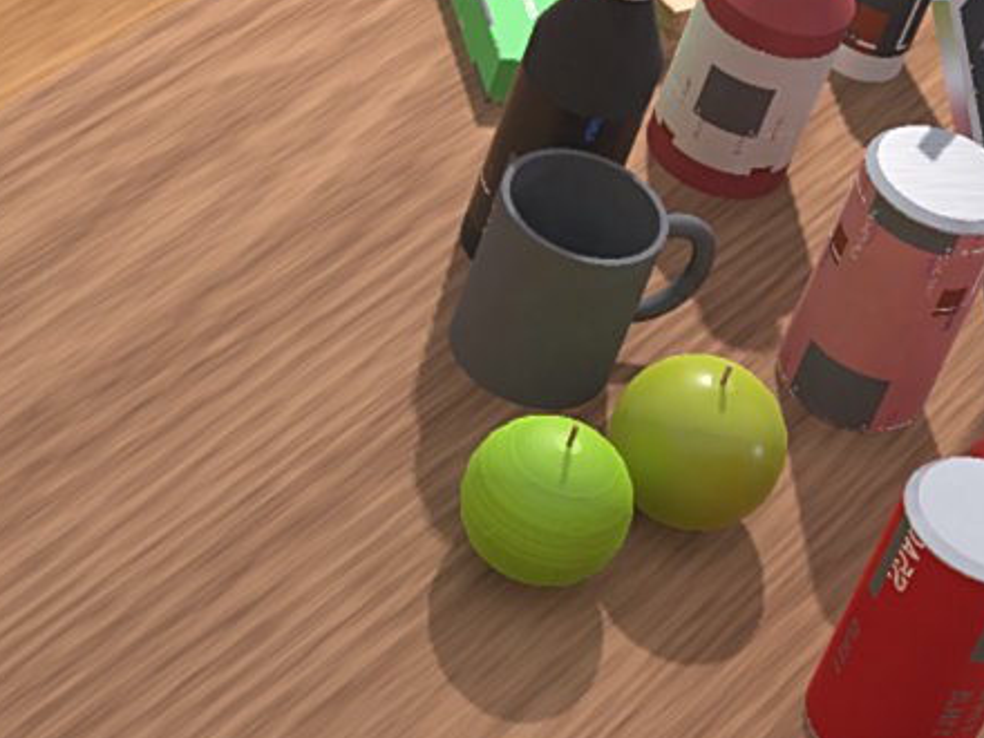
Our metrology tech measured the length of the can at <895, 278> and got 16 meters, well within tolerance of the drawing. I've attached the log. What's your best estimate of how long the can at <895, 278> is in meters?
Roughly 0.13 meters. The 16 meters figure must have the wrong number or unit.

